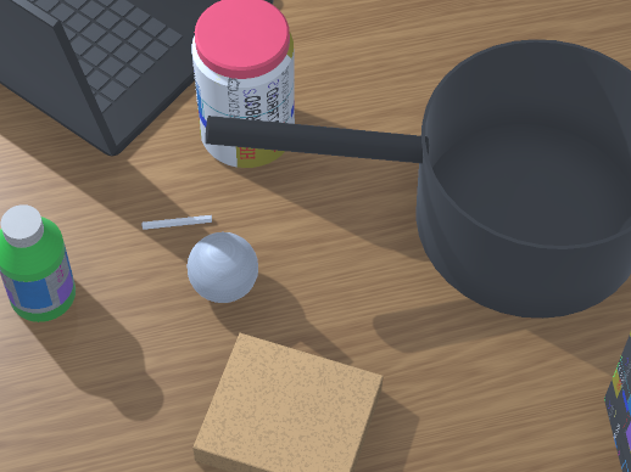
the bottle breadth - 5.1 centimetres
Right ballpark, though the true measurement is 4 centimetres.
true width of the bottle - 4 centimetres
